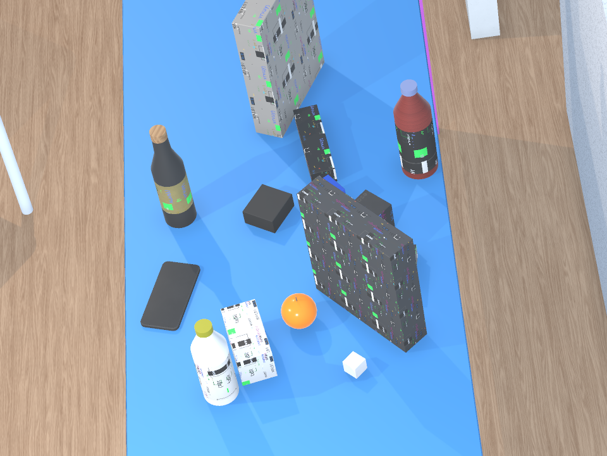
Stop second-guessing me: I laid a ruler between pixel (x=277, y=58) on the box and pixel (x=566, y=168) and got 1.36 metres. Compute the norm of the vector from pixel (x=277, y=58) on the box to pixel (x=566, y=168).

Using the given value, 1.36 metres.

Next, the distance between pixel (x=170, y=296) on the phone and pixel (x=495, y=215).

1.41 metres

